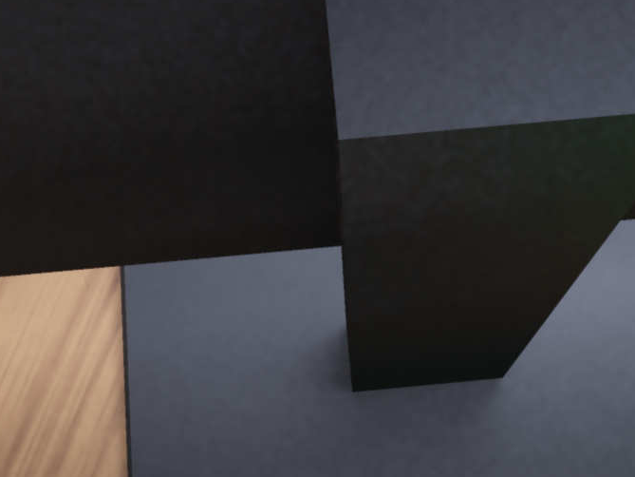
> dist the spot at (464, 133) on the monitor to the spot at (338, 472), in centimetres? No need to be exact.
27
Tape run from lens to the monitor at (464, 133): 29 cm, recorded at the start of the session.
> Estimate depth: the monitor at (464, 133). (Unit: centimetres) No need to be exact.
29
